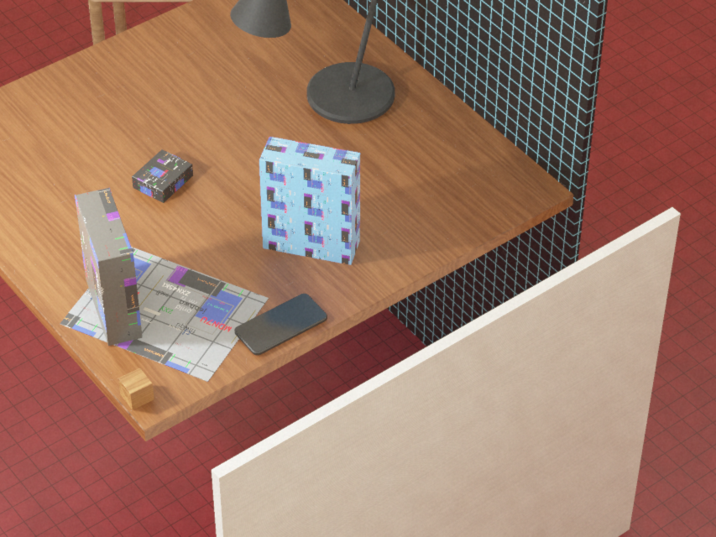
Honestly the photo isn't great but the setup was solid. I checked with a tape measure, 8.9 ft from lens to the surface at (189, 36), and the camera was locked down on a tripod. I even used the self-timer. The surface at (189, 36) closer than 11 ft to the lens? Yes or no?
Yes.
